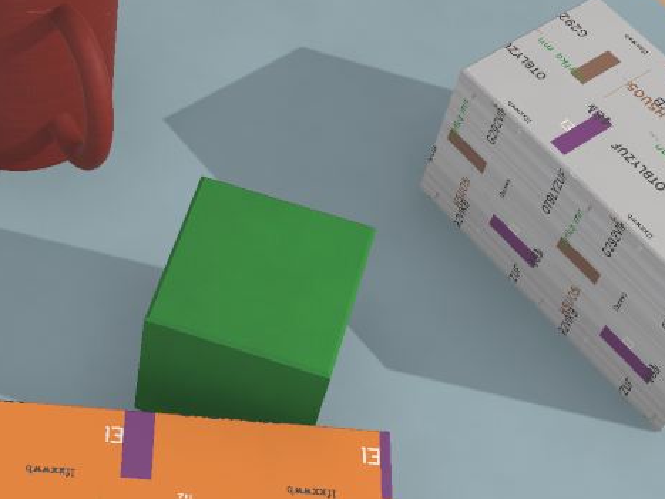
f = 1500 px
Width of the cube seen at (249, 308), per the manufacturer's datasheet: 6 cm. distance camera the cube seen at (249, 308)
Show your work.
Actual span ≈ 6.0 cm (from the question)
Endpoints: (156, 288), (340, 344)
Apparent span = sqrt((340 - 156)^2 + (344 - 288)^2) = 192 px
Distance from the camera = focal length * actual span / apparent span = 1500 * 6.0 / 192 = 46.9 cm
